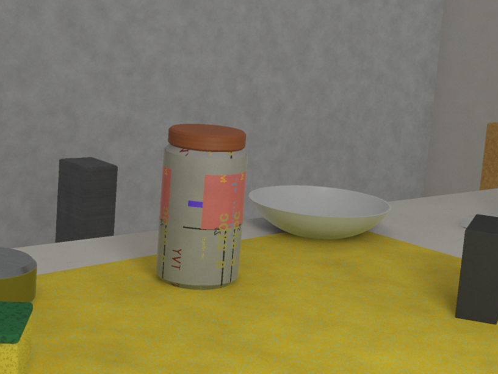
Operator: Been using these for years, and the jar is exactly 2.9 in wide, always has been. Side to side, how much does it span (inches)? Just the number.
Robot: 2.9
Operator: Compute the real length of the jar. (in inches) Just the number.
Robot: 5.9
